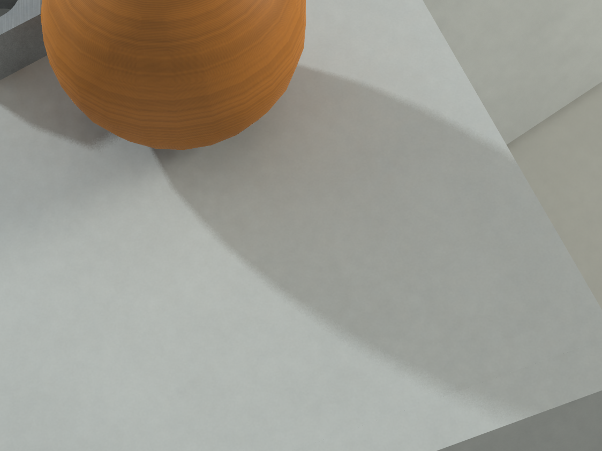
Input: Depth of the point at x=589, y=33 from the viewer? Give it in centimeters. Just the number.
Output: 89.4
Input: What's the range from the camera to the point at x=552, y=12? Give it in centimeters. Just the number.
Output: 83.4
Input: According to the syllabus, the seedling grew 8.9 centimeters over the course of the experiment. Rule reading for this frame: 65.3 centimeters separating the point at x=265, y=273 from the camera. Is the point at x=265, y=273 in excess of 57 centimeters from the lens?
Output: yes
